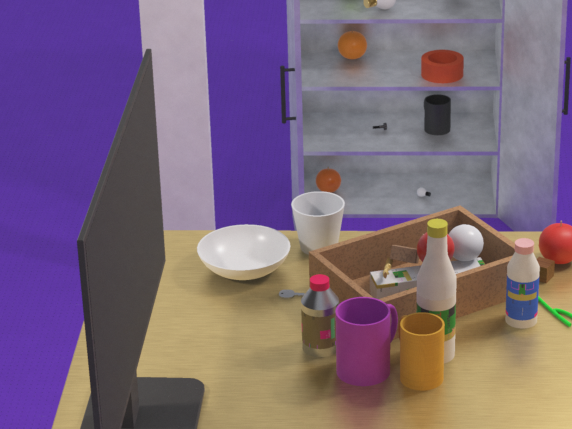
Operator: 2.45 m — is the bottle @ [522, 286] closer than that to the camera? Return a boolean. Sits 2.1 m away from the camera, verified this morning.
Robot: True
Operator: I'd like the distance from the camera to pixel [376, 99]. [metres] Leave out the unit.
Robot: 3.67
